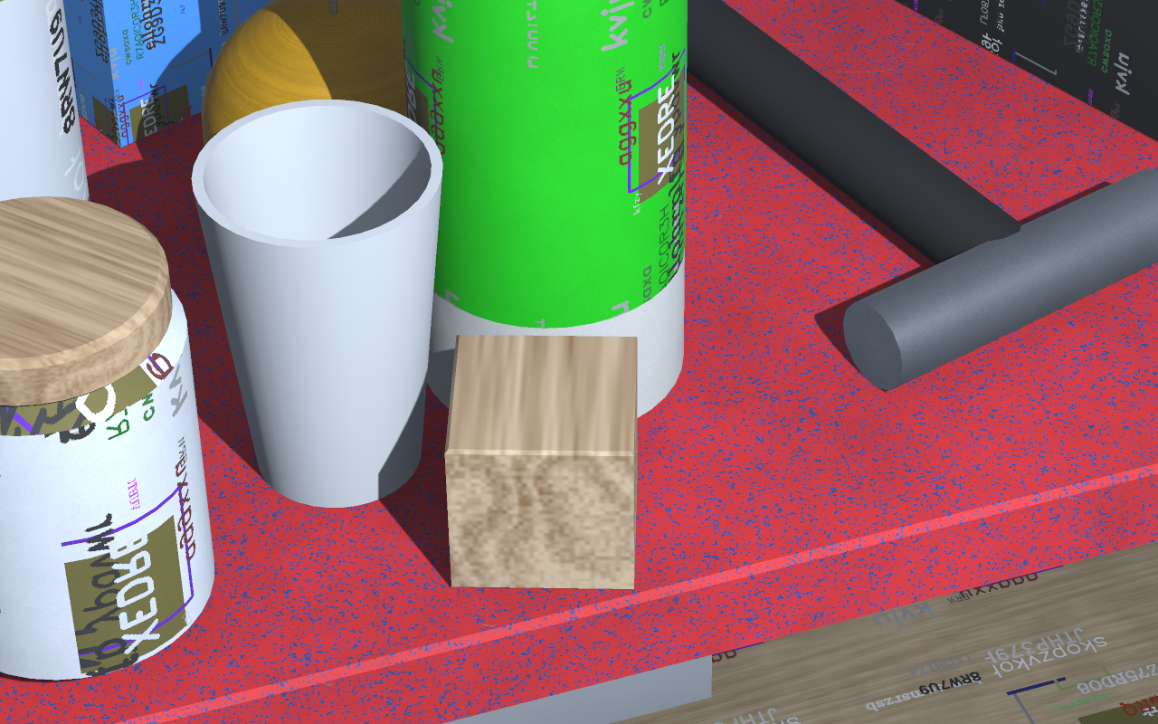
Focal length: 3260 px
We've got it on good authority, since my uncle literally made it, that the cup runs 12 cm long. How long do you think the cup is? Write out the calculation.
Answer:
Actual size ≈ 12.0 cm (your figure)
No estimate is needed, so the answer is 12.0 cm.
